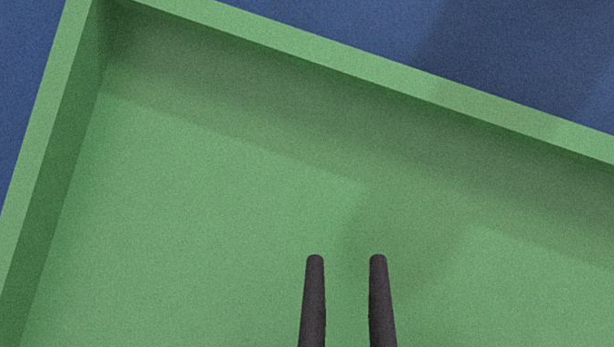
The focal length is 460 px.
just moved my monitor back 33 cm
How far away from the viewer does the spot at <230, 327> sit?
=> around 14.3 cm
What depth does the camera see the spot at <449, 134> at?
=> around 13.5 cm
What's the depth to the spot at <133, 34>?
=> around 14.5 cm
